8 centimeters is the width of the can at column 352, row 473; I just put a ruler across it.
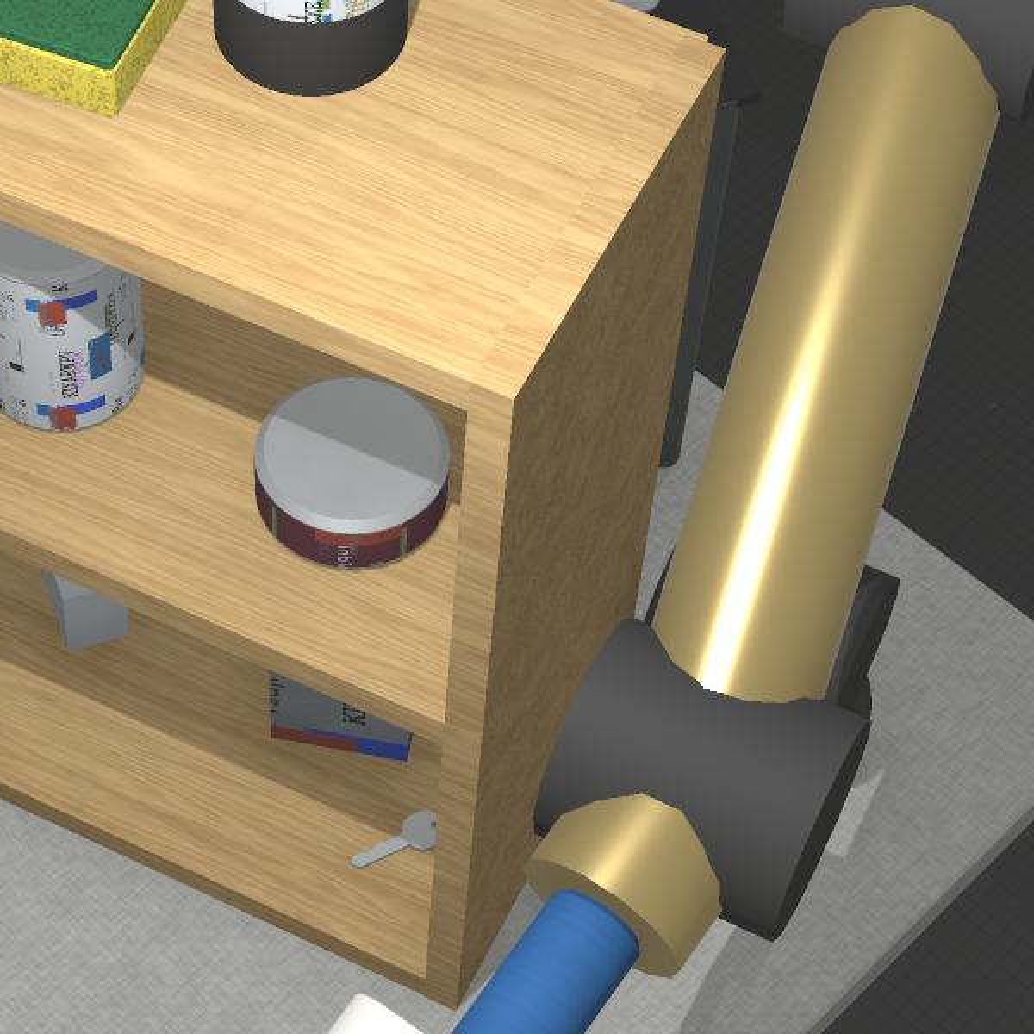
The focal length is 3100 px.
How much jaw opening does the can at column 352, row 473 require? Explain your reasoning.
Physical span = 8.0 cm (your figure)
So the width is 8.0 cm.
